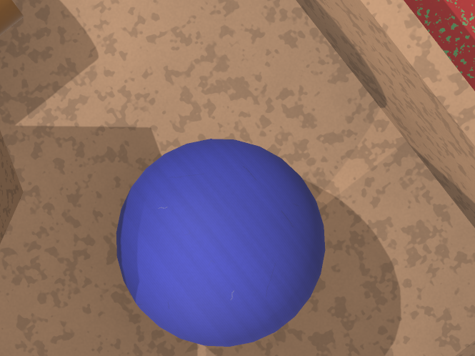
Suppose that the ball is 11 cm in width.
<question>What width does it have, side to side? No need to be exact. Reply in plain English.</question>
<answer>The ball measures 11 cm across.</answer>
